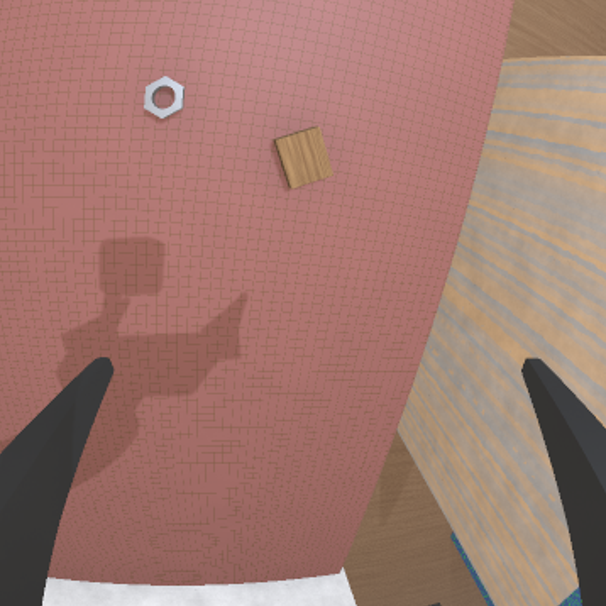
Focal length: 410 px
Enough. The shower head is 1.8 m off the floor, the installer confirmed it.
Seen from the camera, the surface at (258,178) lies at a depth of 0.367 m.
